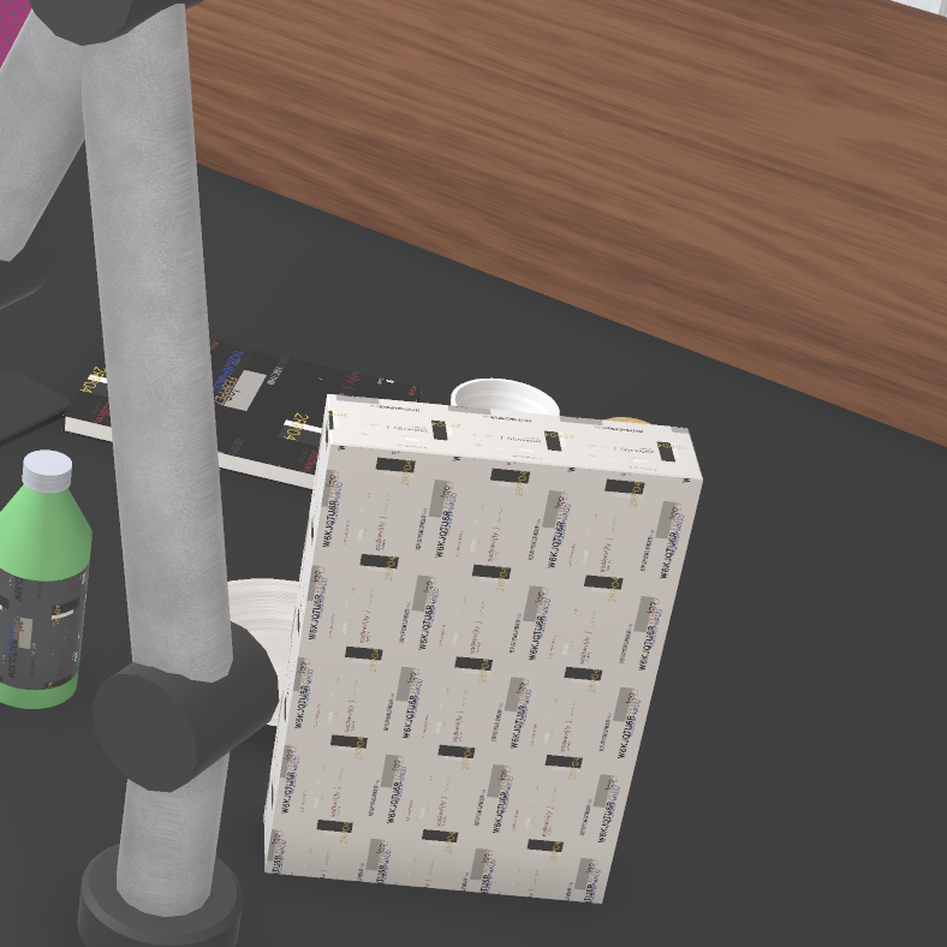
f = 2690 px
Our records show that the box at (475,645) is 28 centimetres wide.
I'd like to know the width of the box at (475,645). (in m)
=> 0.28
